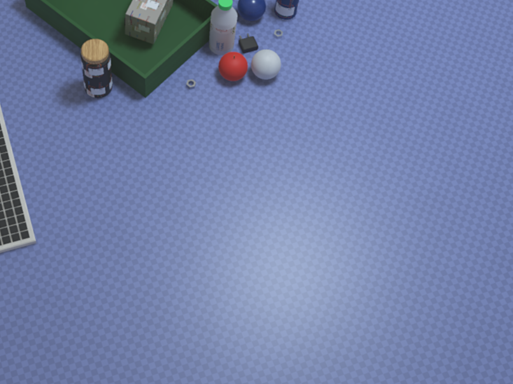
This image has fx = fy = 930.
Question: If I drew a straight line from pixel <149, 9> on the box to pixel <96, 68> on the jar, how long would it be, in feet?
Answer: 0.7 ft

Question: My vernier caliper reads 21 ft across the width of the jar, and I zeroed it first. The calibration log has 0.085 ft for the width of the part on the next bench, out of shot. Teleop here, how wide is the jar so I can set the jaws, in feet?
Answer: About 0.2 ft, going by the photo. Is 21 ft a typo?

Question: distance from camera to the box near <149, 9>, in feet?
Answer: 6.8 ft

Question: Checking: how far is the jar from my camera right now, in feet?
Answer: 6.4 ft

